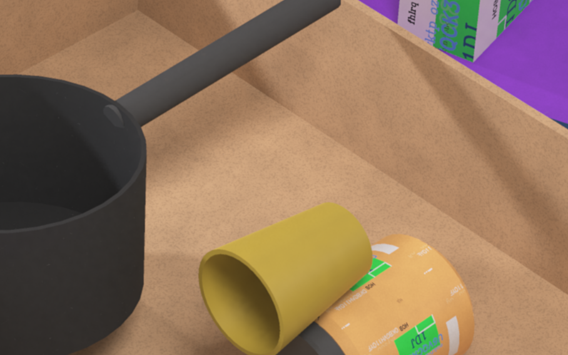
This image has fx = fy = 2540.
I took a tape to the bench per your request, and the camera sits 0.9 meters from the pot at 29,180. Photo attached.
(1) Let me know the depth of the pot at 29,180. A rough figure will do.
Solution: 0.9 meters
